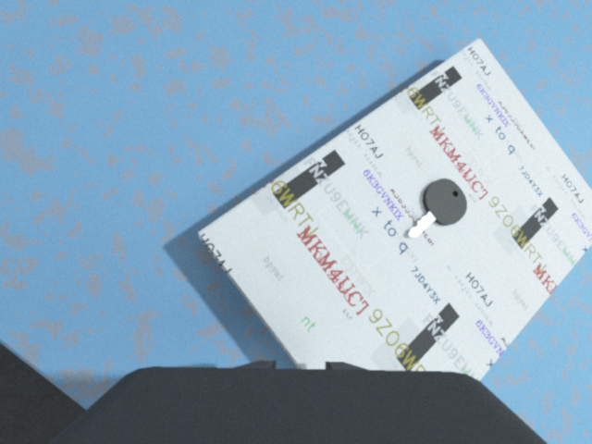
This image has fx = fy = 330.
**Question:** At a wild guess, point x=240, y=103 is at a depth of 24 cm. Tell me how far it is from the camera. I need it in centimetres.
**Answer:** 20.3

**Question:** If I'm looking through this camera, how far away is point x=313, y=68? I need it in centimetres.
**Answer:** 22

